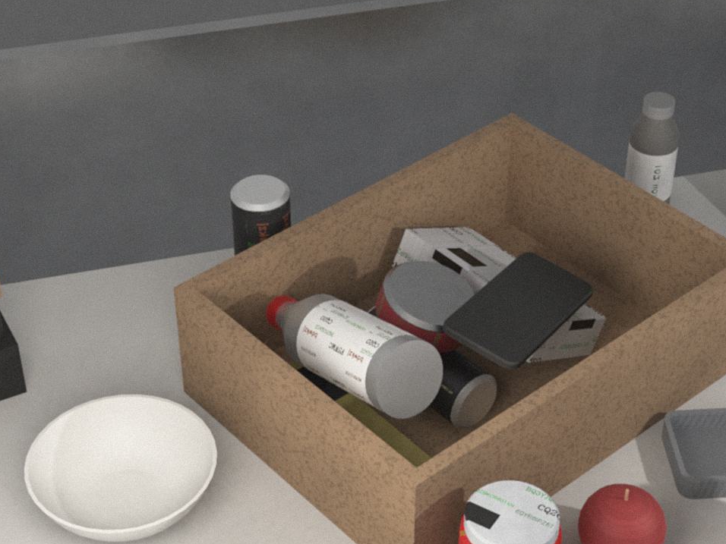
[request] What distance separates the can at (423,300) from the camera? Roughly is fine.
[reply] about 135 cm
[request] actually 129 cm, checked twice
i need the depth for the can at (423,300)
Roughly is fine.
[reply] 129 cm
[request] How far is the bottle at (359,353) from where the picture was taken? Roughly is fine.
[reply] about 120 cm
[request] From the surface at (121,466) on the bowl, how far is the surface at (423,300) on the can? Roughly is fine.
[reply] about 28 cm
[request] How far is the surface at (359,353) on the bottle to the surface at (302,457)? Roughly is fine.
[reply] about 10 cm
